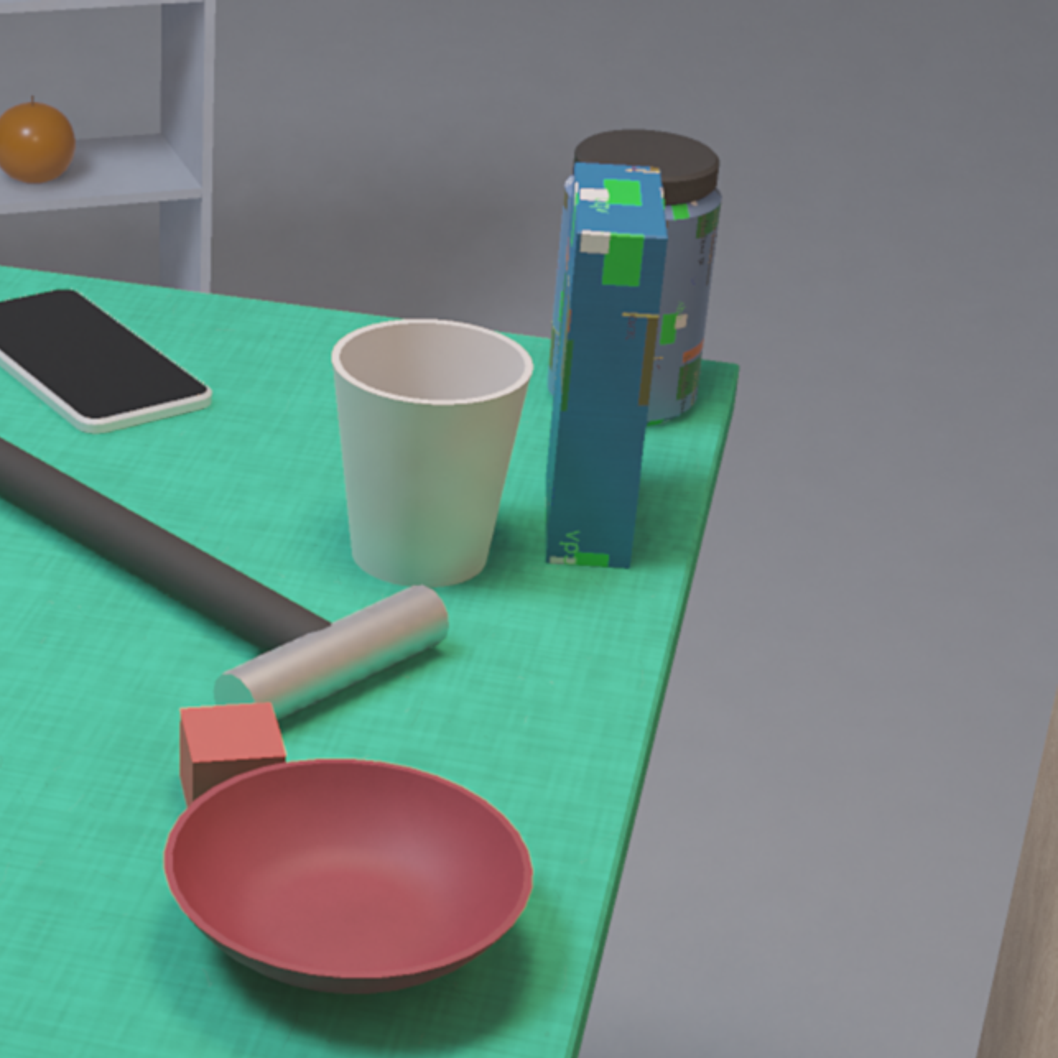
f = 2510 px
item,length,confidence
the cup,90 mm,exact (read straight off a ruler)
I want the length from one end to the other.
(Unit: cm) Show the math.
Real span = 9.0 cm (as stated)
There's nothing to calculate: the length is 9.0 cm.
